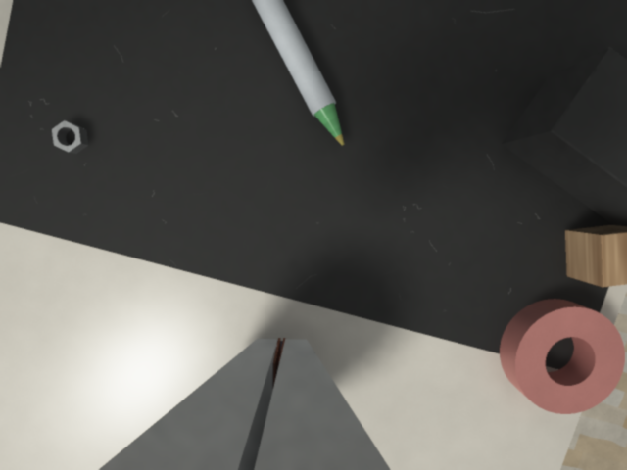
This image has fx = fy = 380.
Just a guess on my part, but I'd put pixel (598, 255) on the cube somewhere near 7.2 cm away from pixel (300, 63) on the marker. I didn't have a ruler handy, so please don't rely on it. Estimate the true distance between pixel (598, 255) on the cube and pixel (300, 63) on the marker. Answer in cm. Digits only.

20.7

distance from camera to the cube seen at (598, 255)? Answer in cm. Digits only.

22.2

